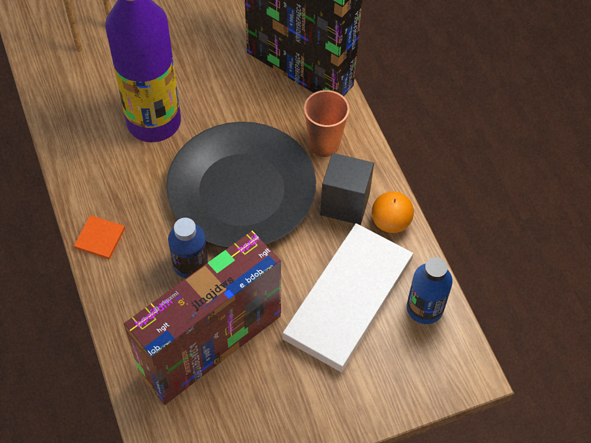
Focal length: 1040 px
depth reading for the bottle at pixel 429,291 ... 142 centimeters
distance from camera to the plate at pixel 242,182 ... 162 centimeters
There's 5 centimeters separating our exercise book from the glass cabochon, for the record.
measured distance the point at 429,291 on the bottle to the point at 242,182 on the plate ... 36 centimeters
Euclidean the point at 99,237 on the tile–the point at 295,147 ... 33 centimeters
